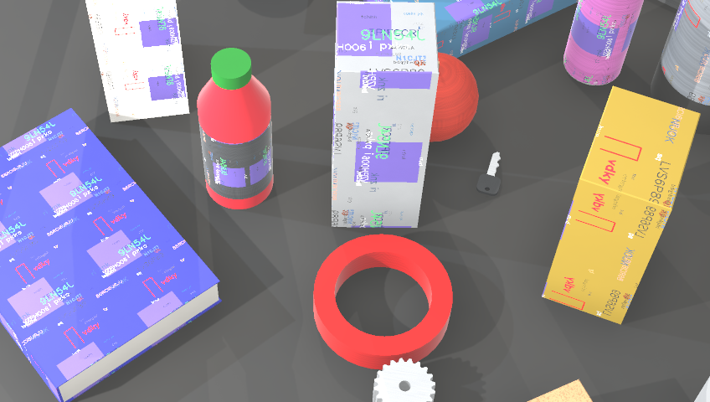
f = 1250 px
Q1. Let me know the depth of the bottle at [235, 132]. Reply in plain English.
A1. The depth is 95.1 centimetres.

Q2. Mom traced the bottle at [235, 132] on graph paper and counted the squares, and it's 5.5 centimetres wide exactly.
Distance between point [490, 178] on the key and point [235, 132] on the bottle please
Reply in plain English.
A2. I get 23.8 centimetres.

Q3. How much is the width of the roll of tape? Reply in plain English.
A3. 10.8 centimetres

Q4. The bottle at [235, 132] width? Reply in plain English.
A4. 5.5 centimetres

